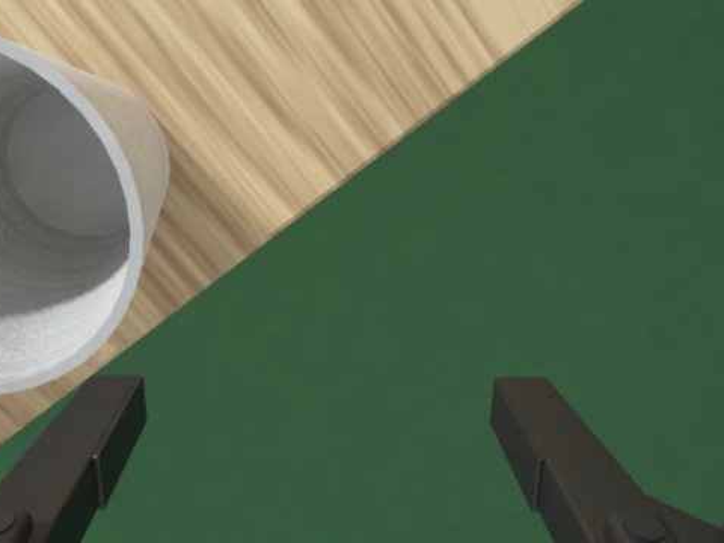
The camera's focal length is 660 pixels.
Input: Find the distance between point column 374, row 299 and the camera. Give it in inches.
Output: 40.1 in
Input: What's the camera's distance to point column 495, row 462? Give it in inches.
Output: 44.2 in
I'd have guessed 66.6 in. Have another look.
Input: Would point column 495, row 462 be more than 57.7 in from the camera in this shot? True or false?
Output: false
